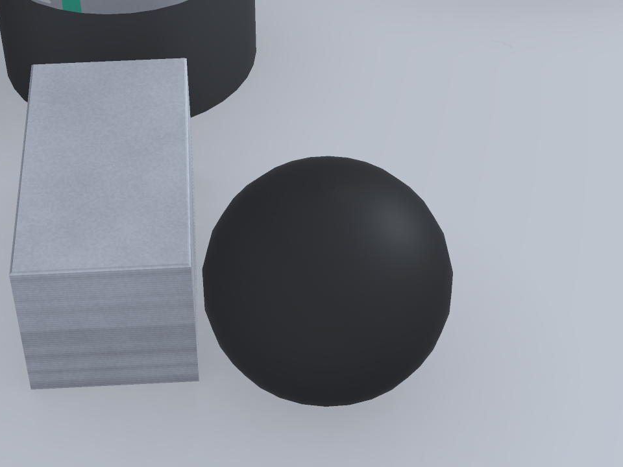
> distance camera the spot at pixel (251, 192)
0.323 m
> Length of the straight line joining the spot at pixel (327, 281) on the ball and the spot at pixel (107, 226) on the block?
0.057 m
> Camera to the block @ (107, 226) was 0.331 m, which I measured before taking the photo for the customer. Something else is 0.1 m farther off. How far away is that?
0.431 m
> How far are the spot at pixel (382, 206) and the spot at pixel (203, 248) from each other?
0.082 m
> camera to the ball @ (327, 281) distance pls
0.306 m
